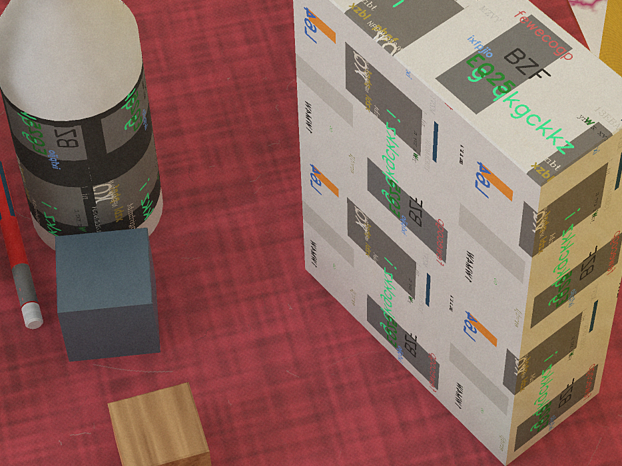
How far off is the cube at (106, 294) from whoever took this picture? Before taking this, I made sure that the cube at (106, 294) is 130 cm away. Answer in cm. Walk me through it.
Depth ≈ 130.0 cm, as given
So the depth is 130.0 cm.
